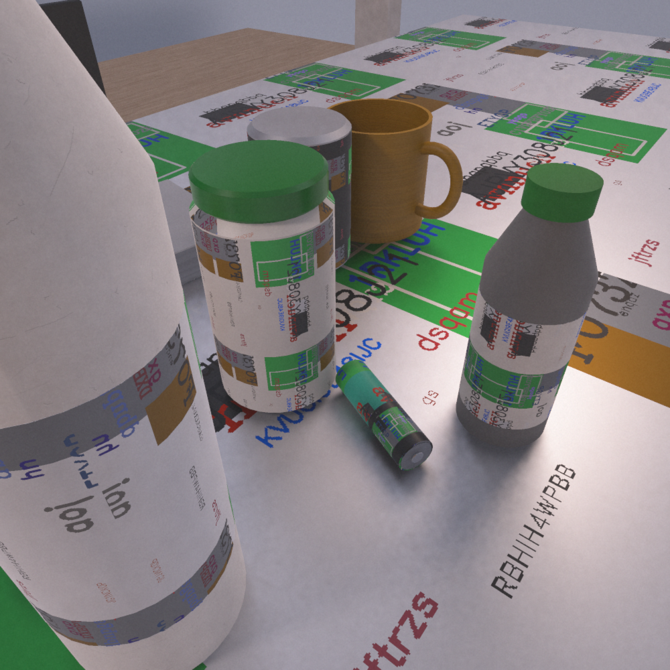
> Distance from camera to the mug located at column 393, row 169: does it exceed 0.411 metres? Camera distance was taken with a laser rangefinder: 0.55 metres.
yes
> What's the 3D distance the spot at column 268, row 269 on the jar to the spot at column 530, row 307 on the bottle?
0.153 metres
